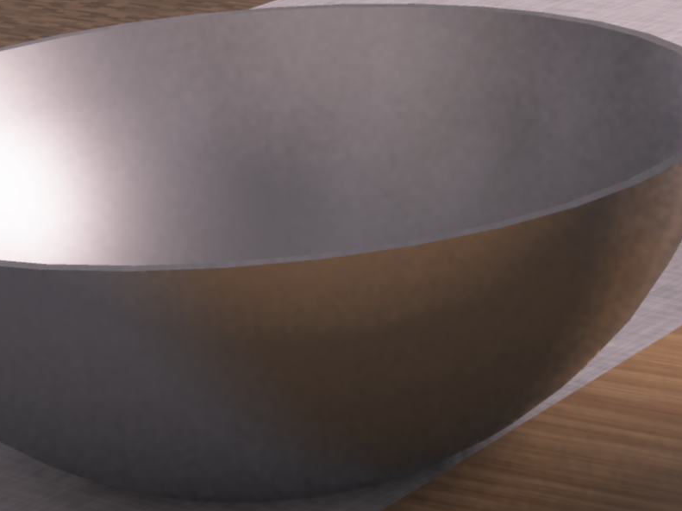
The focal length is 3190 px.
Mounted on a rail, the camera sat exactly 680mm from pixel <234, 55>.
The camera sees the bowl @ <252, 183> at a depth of 675mm.
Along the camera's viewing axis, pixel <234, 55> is 680mm out.
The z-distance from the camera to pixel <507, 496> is 572mm.
